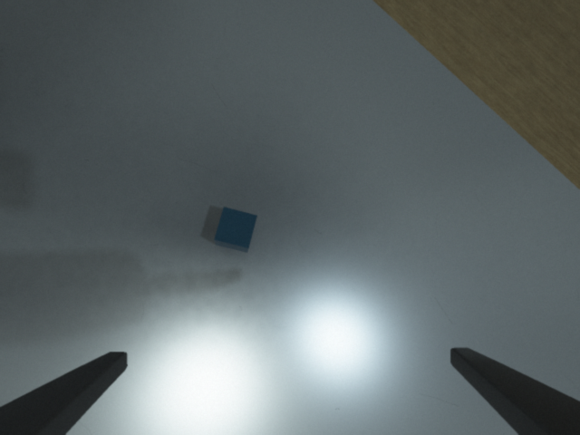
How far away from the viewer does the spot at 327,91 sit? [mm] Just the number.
315
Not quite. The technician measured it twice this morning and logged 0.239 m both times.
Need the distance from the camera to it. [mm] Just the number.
239
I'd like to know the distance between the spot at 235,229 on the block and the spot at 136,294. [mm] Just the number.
70
